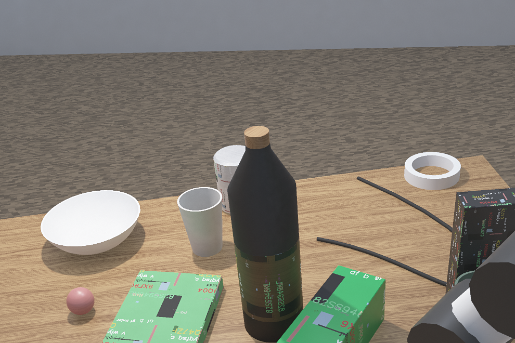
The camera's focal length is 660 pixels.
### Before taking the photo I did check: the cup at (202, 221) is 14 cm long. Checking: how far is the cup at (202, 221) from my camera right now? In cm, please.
128.3

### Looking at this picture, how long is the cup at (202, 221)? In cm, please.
14

